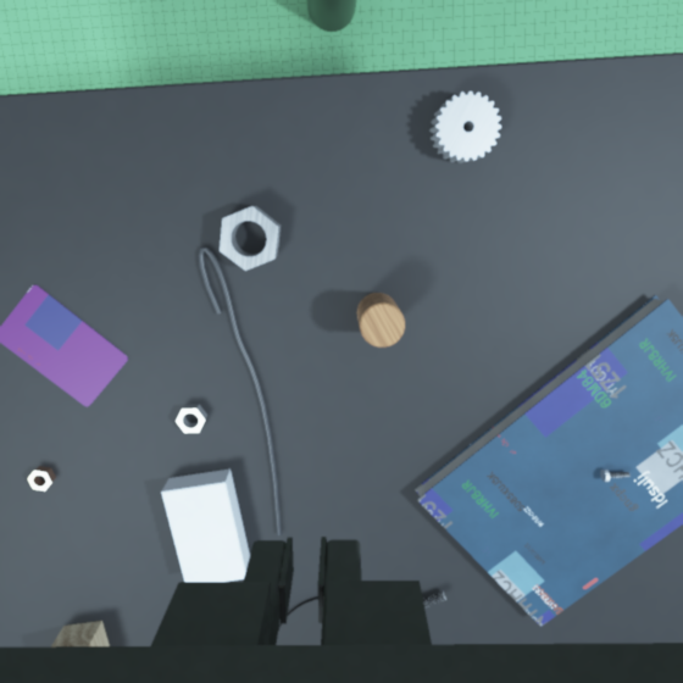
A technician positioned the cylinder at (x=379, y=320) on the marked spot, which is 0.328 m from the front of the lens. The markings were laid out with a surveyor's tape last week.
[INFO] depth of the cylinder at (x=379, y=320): 0.328 m
